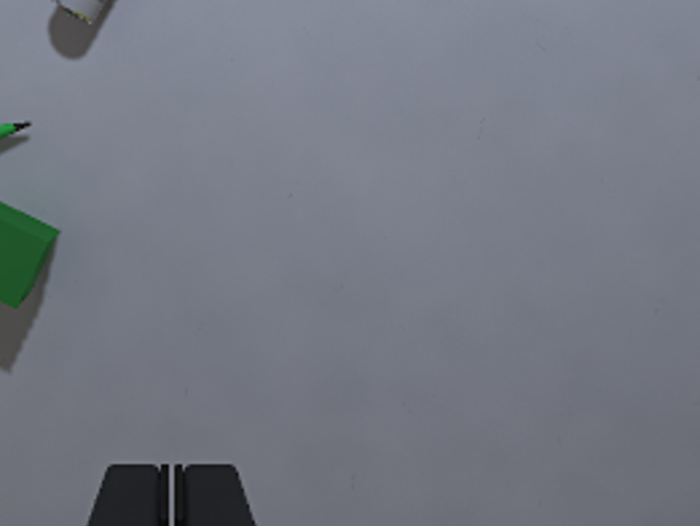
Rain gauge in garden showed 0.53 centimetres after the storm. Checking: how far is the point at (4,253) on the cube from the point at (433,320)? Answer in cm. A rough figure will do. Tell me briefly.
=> Somewhere around 17 centimetres.
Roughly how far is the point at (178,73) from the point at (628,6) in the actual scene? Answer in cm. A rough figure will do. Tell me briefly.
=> About 18 centimetres.
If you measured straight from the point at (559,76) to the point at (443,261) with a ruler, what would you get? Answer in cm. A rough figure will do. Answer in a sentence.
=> My estimate is 8 centimetres.
